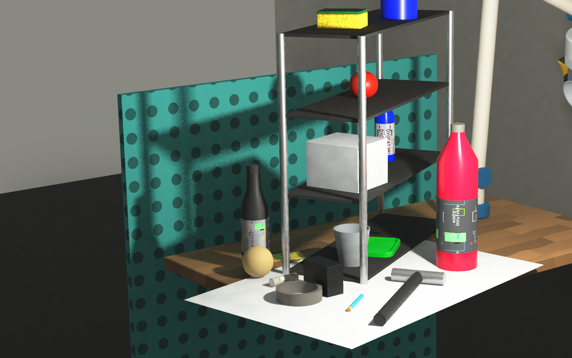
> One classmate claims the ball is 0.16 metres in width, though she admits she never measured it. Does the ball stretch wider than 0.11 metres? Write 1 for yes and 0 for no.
0
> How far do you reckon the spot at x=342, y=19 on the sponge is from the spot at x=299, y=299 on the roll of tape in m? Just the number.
0.59
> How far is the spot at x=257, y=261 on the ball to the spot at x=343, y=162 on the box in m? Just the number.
0.28
